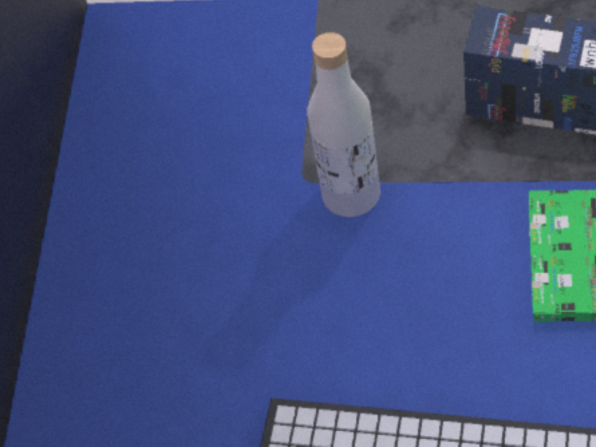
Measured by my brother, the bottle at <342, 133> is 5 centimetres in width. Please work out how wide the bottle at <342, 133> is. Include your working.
Actual size = 5.0 cm (given)
Answer: 5.0 cm
